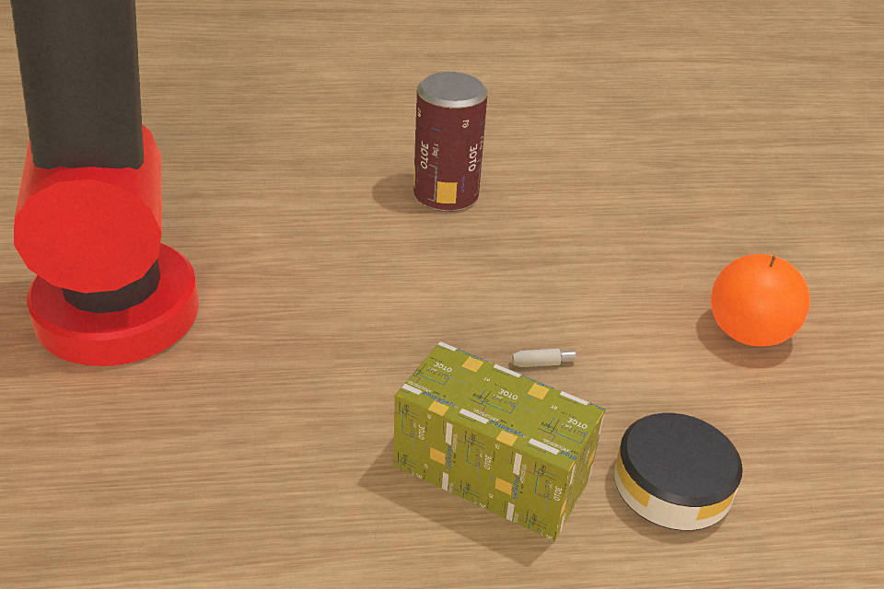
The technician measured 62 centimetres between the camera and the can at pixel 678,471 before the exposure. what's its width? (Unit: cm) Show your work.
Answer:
Distance from the camera ~ 62.0 cm, as given
Edges: (618, 449), (734, 493)
Span in pixels = sqrt((734 - 618)**2 + (493 - 449)**2) = 124 px
Focal length ~ 950 px
True span = distance from the camera * span in pixels / focal length = 62.0 * 124 / 950 = 8.1 cm
